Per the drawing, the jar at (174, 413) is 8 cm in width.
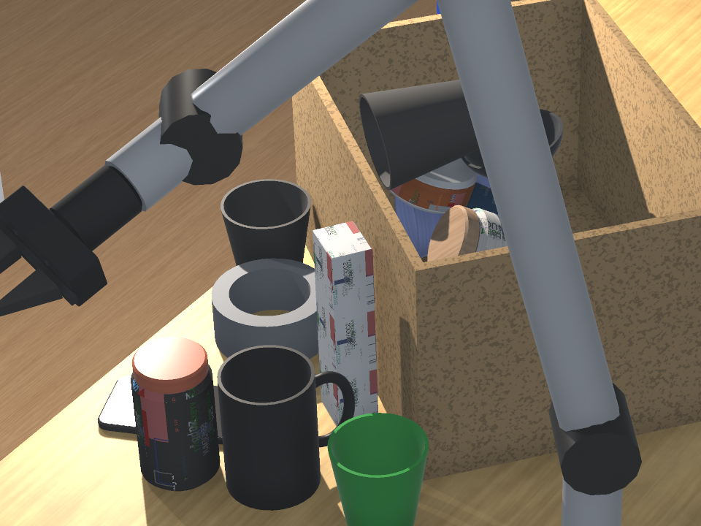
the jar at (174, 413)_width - 8 cm.
